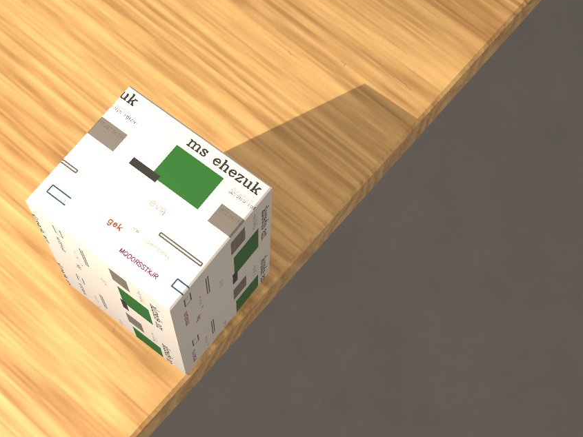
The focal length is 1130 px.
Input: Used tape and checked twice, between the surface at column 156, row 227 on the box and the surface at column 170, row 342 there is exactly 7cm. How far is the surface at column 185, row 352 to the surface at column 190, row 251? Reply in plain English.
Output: I get 8.1cm.
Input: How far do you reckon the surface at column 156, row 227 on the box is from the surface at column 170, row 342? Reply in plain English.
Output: It comes to 7cm.
